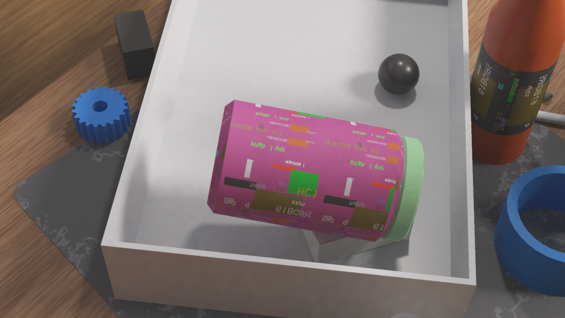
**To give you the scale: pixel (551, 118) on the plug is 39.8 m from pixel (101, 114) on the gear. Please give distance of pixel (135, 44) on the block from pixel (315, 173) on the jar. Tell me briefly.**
Around 27.2 cm, point to point.

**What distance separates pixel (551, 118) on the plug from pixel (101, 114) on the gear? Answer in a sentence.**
About 39.8 cm, going by the photo. Is 39.8 m a typo?

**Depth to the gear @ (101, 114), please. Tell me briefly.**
Estimated at 74.4 cm.

